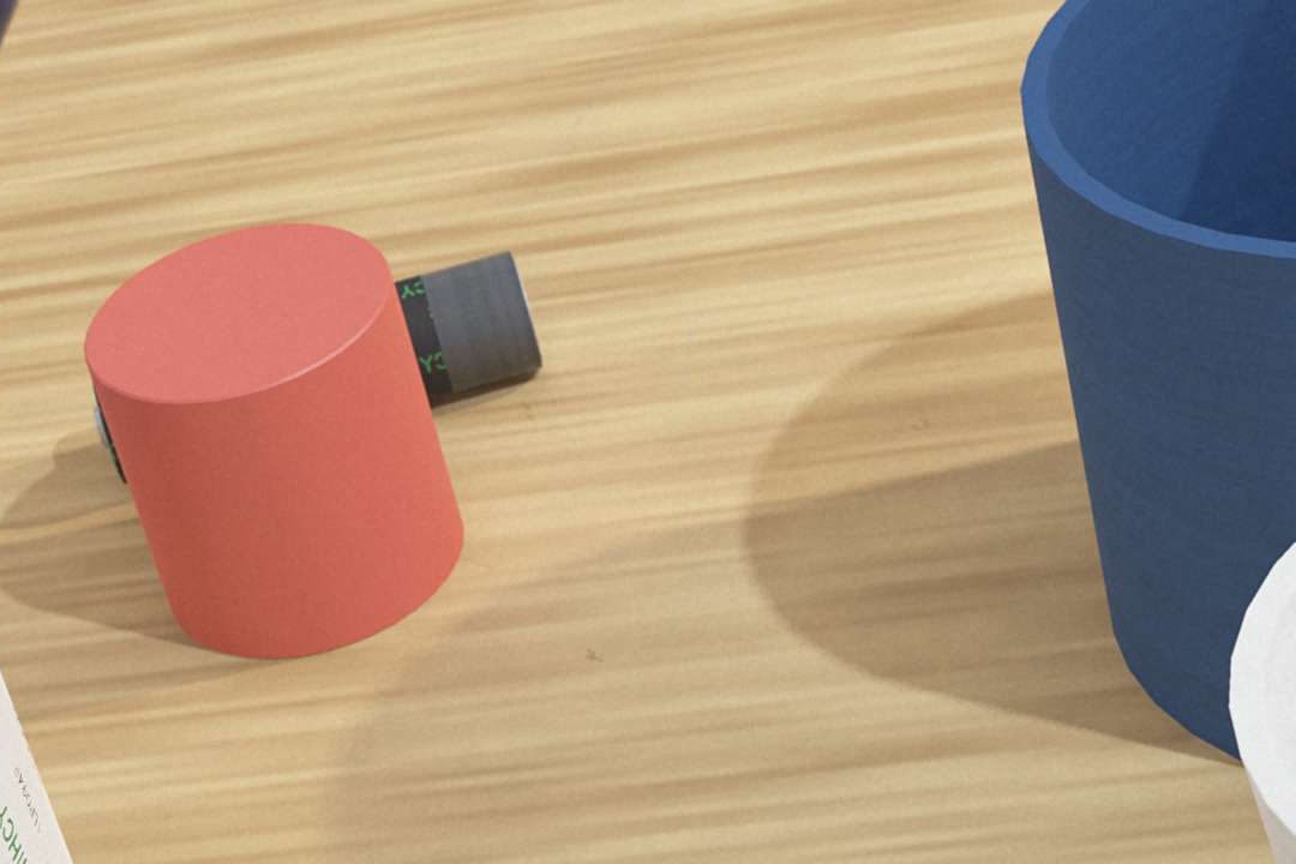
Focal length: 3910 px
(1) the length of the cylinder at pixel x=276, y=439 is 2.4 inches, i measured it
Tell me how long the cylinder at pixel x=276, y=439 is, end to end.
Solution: 2.4 inches
